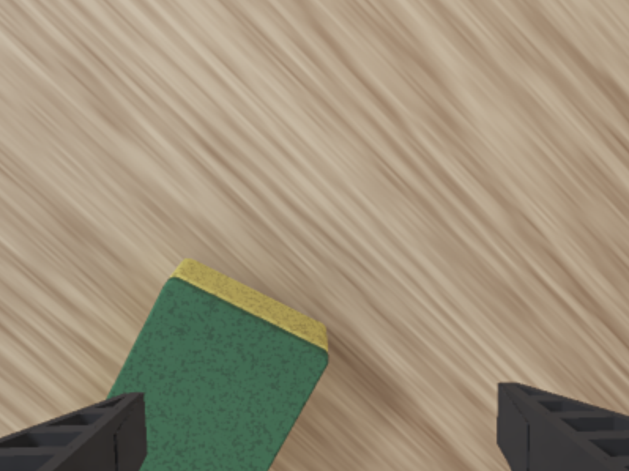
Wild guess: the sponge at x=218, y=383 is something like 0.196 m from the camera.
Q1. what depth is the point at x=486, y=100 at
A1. 0.223 m

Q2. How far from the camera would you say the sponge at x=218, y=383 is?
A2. 0.213 m

